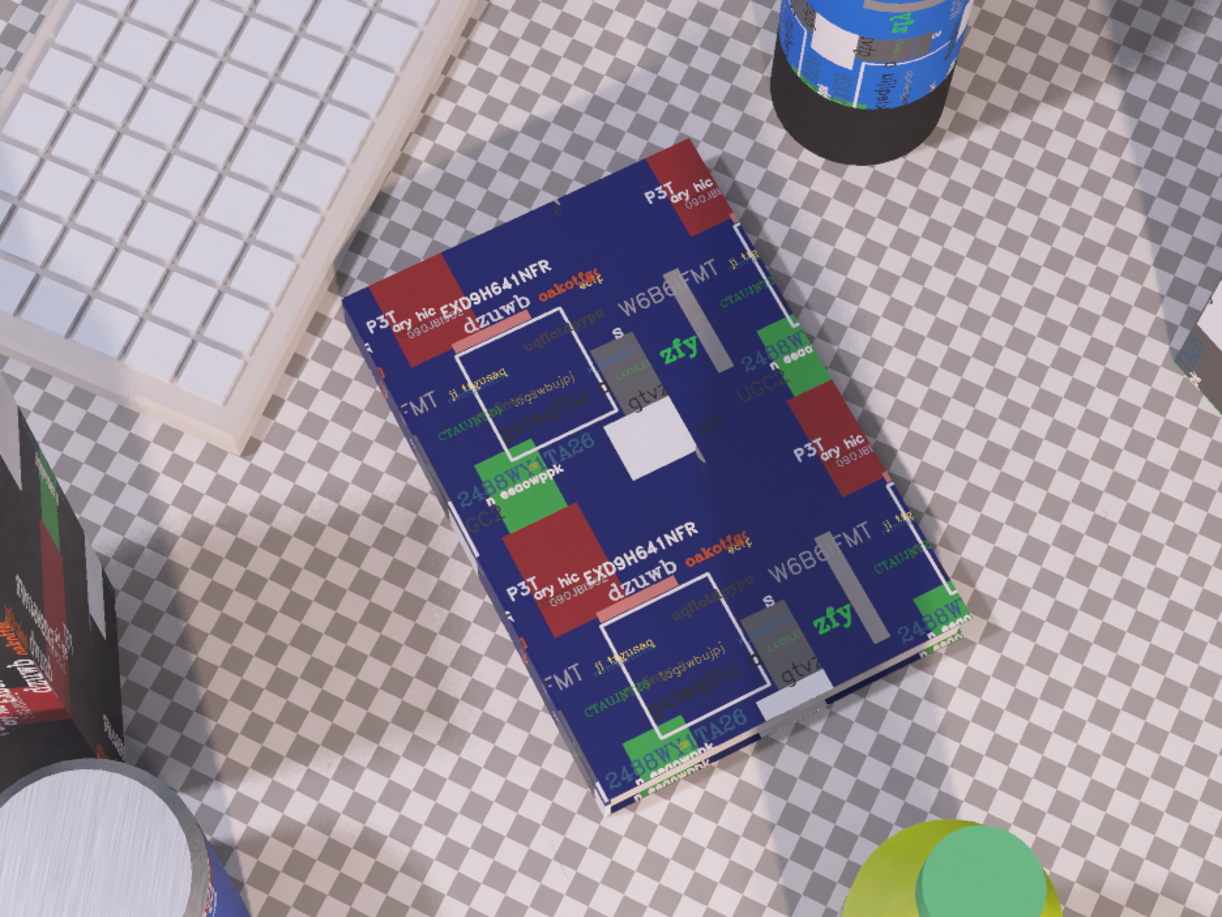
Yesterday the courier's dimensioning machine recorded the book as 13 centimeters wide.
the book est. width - 13 centimeters.
